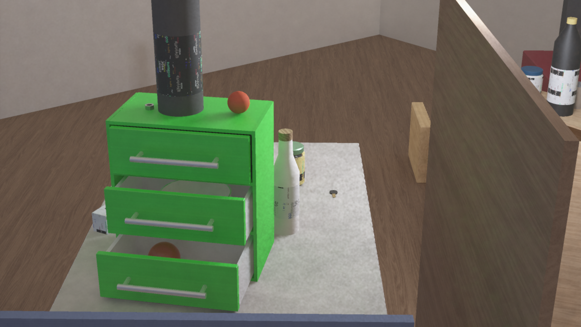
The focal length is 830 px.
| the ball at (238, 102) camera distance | 5.1 ft. |
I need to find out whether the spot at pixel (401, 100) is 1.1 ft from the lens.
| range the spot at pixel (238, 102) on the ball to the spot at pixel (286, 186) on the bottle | 0.9 ft. |
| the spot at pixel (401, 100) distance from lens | 16.4 ft. |
